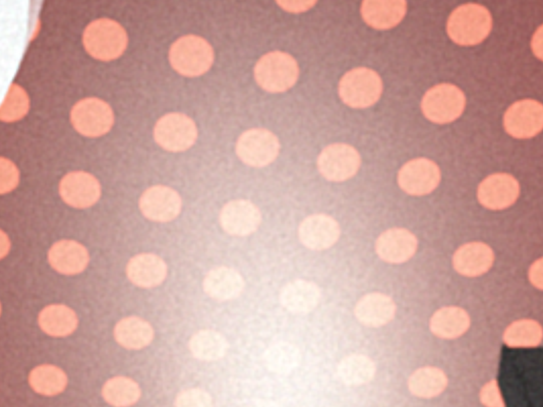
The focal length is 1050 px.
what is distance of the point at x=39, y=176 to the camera 252 mm
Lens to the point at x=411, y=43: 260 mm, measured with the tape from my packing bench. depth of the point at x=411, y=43 260 mm
